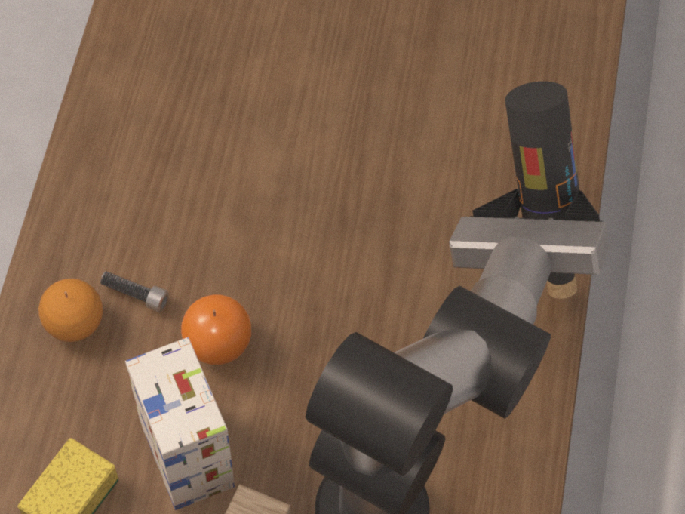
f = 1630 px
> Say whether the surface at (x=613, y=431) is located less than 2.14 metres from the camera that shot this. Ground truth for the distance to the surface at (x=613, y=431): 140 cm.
yes
